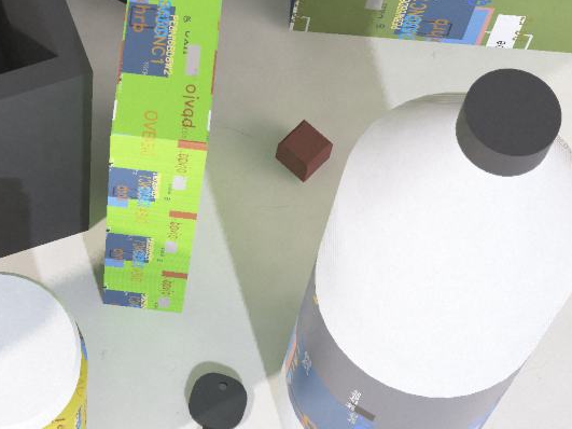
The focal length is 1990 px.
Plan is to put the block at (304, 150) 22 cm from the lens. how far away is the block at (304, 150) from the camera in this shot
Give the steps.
True size ≈ 2.2 cm
Edge pixels: (287, 167), (320, 133)
Size in the image = sqrt((320 - 287)^2 + (167 - 133)^2) = 47 px
Depth = focal length * true size / size in the image = 1990 * 2.2 / 47 = 93.1 cm
